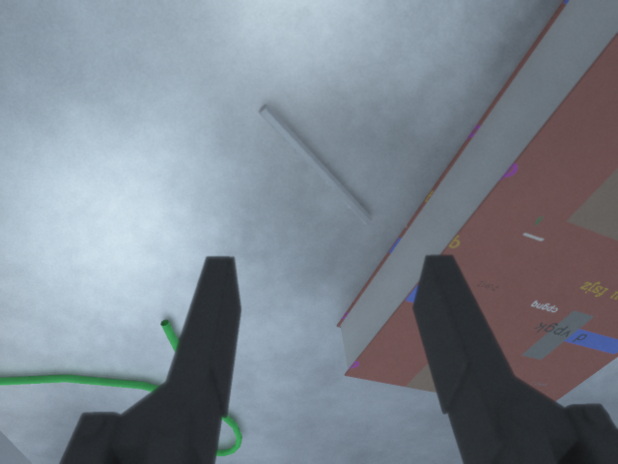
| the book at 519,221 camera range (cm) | 16.9 |
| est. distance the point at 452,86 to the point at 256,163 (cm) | 8.8 |
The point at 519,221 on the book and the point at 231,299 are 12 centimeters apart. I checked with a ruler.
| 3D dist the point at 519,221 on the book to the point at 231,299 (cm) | 12 |
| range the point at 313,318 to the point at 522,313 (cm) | 11.2 |
